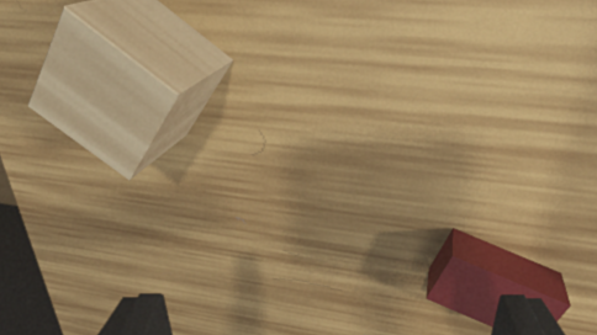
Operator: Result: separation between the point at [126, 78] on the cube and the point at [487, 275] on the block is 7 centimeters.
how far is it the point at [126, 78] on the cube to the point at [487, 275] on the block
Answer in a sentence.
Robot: The segment joining the point at [126, 78] on the cube and the point at [487, 275] on the block has a length of 7 centimeters.
